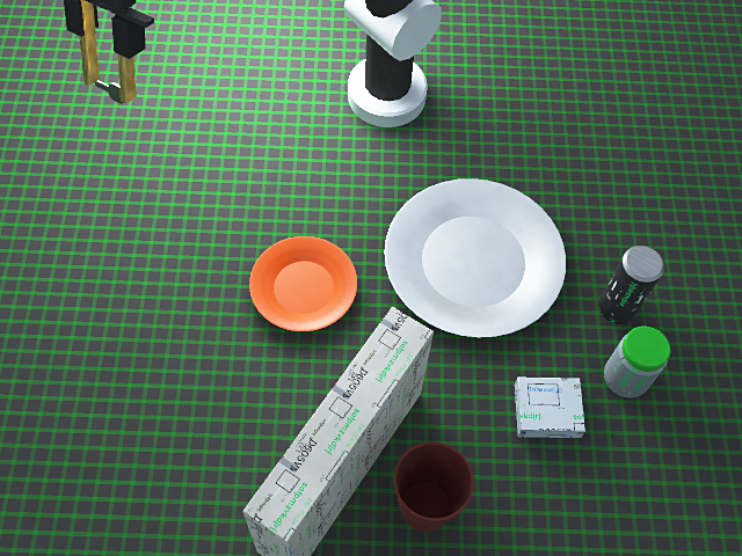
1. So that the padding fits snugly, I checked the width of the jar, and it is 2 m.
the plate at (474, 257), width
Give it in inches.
~10 inches
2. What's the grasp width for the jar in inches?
I think there's been a mix-up: it looks like 2 inches, not 2 m.
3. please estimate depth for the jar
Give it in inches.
~46 inches
